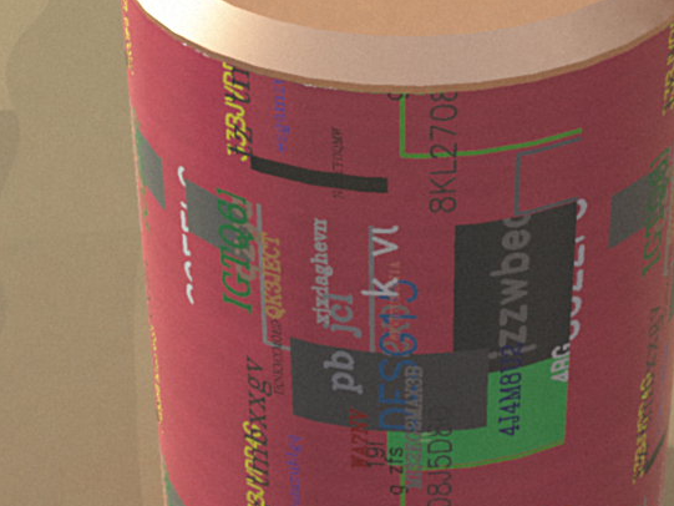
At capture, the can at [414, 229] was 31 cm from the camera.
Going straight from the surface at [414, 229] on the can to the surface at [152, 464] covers 14.3 cm.
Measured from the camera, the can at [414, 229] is 31 cm away.
